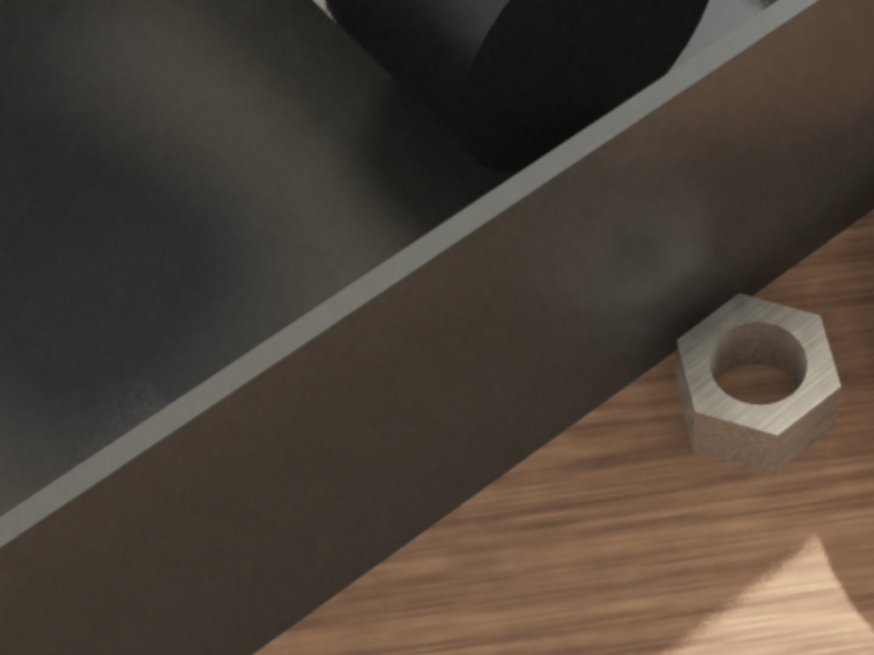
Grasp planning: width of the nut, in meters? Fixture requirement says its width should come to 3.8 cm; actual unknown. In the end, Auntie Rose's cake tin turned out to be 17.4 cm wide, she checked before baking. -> The width of the nut is 0.028 meters.
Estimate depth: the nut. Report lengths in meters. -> The range from the camera to the nut is 0.446 meters.
